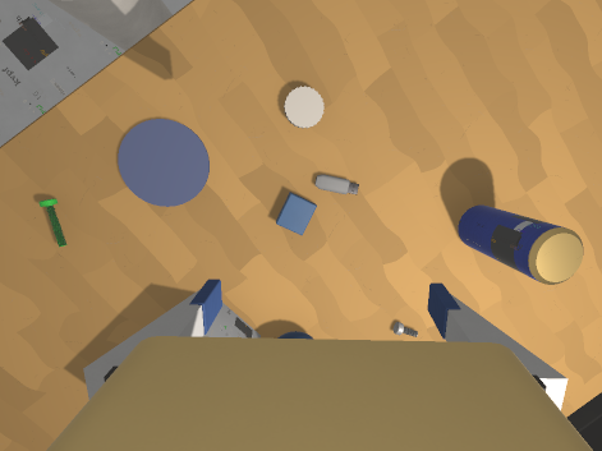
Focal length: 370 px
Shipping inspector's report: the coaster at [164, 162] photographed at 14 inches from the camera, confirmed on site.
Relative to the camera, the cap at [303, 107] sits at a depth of 13.6 inches.
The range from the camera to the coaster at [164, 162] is 14 inches.
